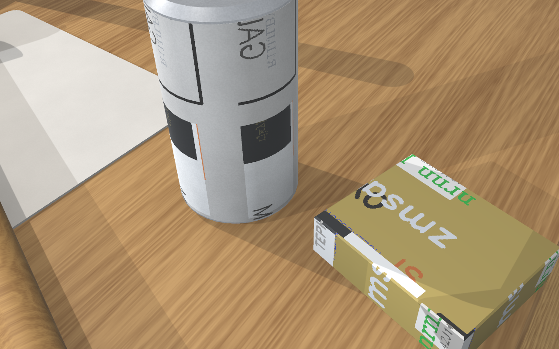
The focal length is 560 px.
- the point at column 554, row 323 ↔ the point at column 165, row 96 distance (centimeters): 111.3
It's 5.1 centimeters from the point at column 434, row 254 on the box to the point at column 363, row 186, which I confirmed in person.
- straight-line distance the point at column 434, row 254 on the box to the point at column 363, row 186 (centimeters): 5.1
